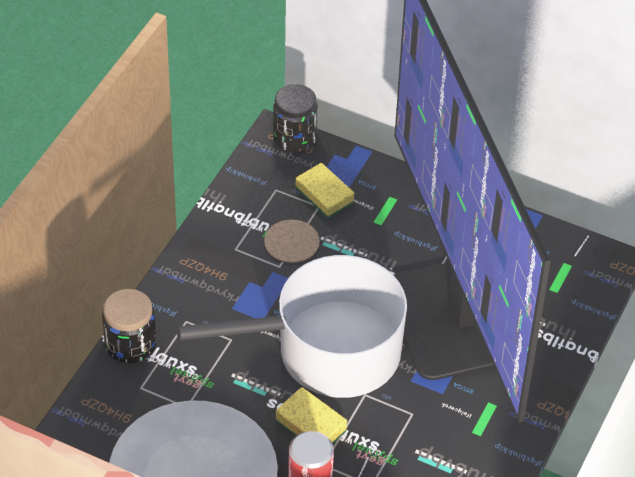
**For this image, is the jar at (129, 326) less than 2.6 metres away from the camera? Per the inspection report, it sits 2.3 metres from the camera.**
Yes.

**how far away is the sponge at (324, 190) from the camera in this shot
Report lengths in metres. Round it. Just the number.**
2.5

